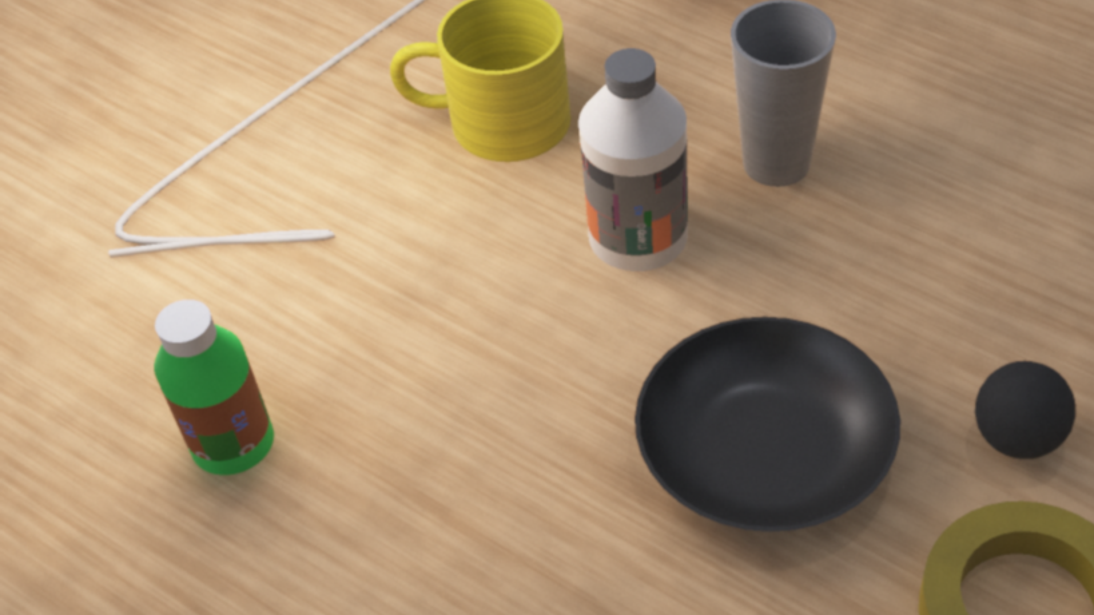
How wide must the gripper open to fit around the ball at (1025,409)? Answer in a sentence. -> The width across the ball at (1025,409) works out to 5.5 centimeters.
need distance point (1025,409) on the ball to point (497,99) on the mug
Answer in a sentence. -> The segment joining point (1025,409) on the ball and point (497,99) on the mug has a length of 40.1 centimeters.
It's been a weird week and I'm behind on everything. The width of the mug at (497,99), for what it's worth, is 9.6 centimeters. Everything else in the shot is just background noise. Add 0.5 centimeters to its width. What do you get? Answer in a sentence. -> That comes to 10.1 centimeters.
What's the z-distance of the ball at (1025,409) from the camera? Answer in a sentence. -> The ball at (1025,409) is at a depth of 88.1 centimeters.
